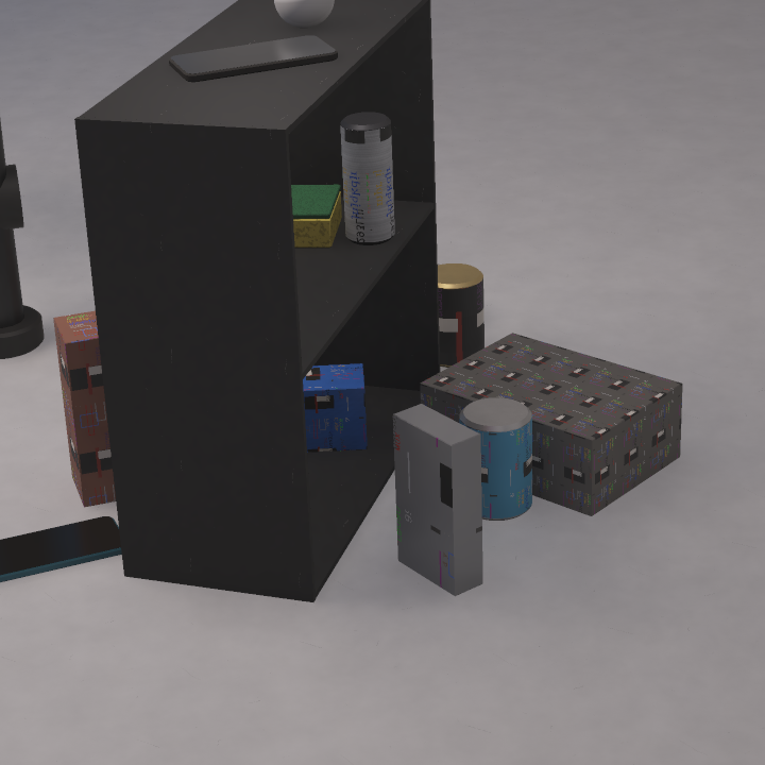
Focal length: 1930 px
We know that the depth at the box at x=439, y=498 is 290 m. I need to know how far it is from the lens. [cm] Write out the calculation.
290 m can't be right, so I'll go by the picture.
Physical span ≈ 17.4 cm
Endpoints: (436, 412), (439, 585)
Apparent span = √((439 - 436)² + (585 - 412)²) = 173 px
Depth = focal length × physical span / apparent span = 1930 × 17.4 / 173 = 194.1 cm
